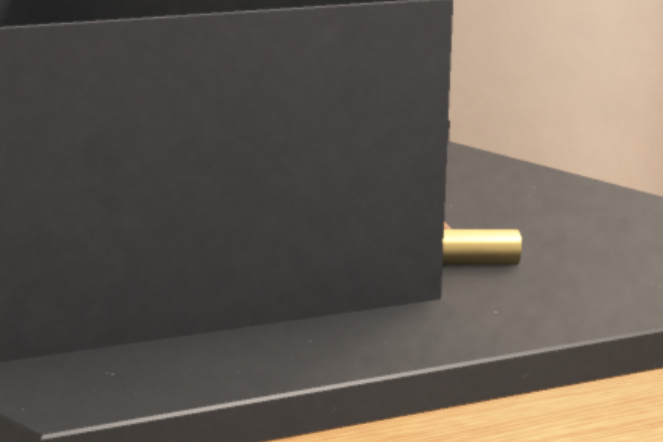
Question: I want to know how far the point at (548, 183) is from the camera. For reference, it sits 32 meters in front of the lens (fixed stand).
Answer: 32 meters can't be right. It looks like about 2.28 meters.

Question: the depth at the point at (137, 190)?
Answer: Around 1.69 meters

